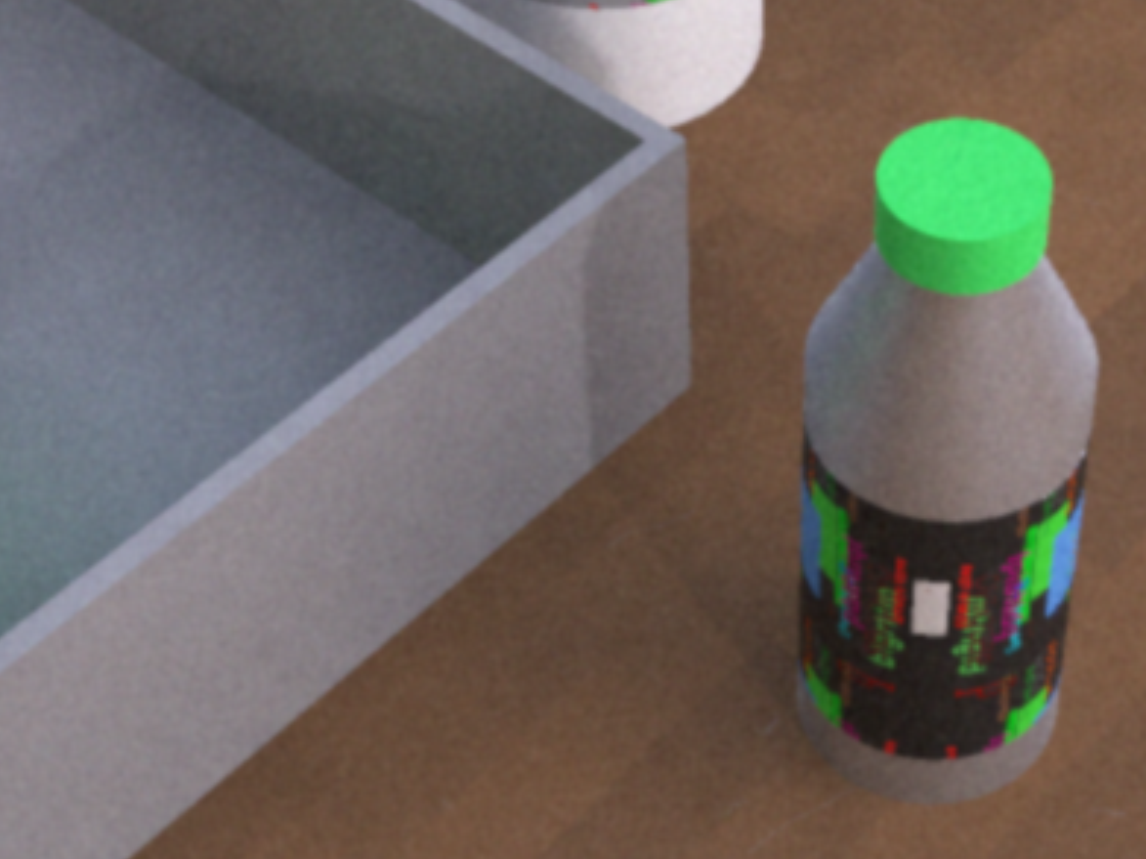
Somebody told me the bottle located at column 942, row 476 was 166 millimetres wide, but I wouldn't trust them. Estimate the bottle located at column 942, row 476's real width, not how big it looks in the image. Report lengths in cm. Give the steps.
Depth: about 57.0 cm
Edge pixels: (805, 449), (1086, 474)
Apparent span = sqrt((1086 - 805)^2 + (474 - 449)^2) = 282 px
Focal length: about 3140 px
True span = depth * apparent span / focal length = 57.0 * 282 / 3140 = 5.1 cm
